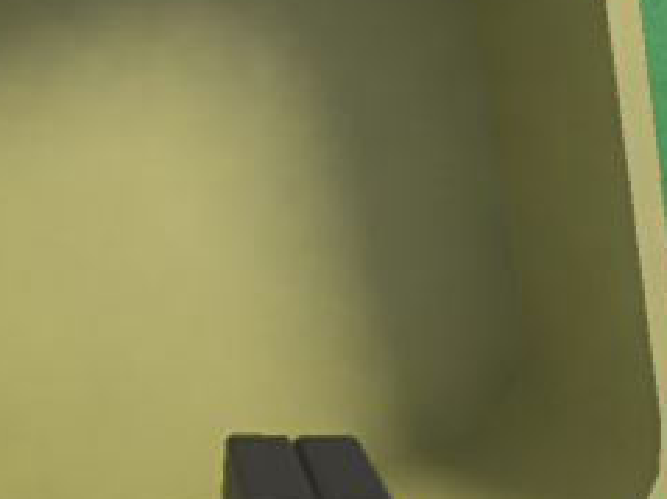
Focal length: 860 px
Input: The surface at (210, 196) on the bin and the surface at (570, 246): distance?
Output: Close to 0.085 m.
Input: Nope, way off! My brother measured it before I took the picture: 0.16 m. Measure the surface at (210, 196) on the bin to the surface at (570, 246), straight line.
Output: I get 0.16 m.
